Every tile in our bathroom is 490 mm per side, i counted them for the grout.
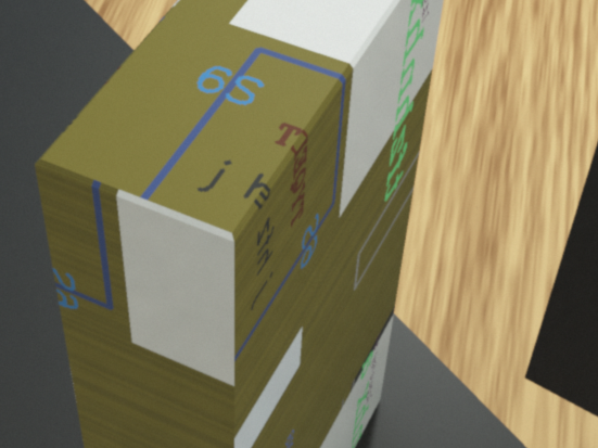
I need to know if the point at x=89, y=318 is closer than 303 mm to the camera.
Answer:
Yes.
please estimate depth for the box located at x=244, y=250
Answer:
191 mm.
